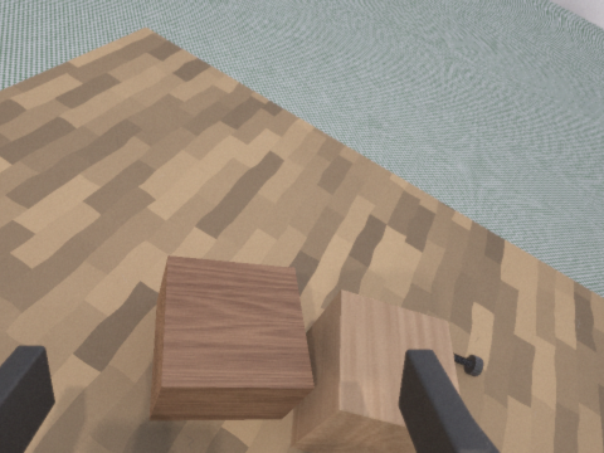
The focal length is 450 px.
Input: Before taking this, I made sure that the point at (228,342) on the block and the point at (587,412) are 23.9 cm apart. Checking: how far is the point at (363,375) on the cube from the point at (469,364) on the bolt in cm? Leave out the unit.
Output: 11.5
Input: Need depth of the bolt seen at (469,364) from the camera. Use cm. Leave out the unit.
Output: 26.9
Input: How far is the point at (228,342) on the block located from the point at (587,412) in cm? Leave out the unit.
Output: 23.9
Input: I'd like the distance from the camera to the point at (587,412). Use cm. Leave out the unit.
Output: 28.8
